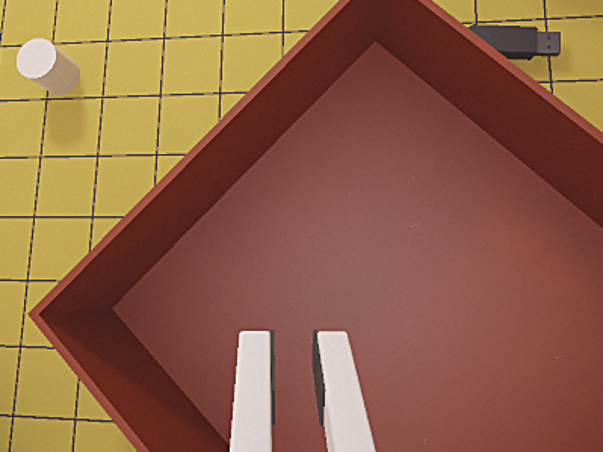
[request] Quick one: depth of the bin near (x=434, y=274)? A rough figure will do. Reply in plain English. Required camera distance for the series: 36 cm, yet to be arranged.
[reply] The camera is 28 cm from the bin near (x=434, y=274).
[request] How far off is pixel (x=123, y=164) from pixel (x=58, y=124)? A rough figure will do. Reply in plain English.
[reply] I'd say 5 cm.
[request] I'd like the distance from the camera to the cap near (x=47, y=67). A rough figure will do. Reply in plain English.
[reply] Around 29 cm.
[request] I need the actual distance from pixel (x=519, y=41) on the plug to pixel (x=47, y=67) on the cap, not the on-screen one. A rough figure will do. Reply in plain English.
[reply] Somewhere around 25 cm.
